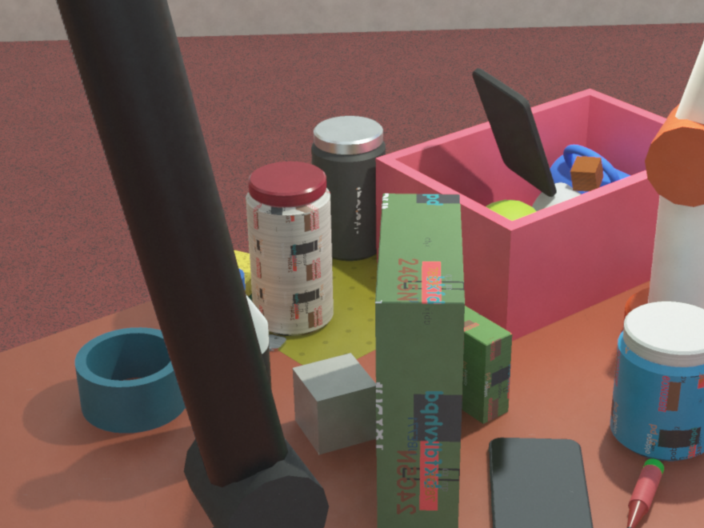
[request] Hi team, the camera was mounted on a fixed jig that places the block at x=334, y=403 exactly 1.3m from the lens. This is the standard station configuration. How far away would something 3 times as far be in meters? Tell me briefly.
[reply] That comes to 3.9m.
